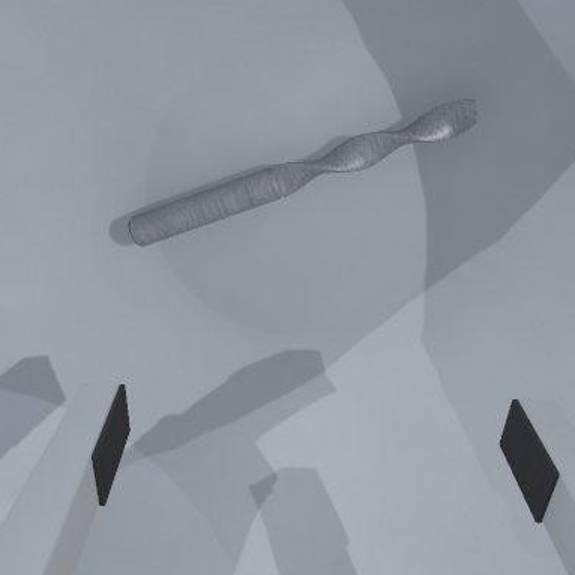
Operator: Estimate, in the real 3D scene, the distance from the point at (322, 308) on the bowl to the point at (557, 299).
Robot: 0.056 m
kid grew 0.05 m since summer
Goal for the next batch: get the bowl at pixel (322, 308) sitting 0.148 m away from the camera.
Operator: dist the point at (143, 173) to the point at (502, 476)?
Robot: 0.112 m
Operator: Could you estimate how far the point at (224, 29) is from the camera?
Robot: 0.112 m
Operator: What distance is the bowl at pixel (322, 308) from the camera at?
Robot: 0.144 m
